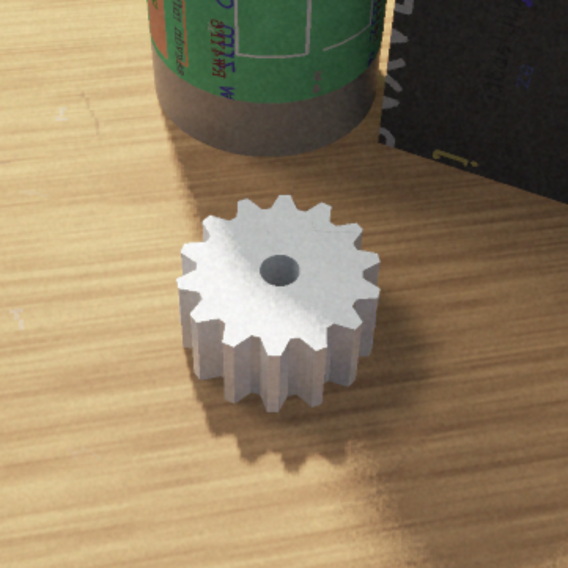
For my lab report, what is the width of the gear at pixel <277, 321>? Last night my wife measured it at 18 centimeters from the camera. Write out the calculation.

Depth = 18.0 cm (given)
Edges: (180, 308), (378, 298)
Size in pixels = √((378 − 180)² + (308 − 298)²) = 198 px
Focal length ≈ 1110 px
Real size = depth × size in pixels / focal length = 18.0 × 198 / 1110 = 3.2 cm
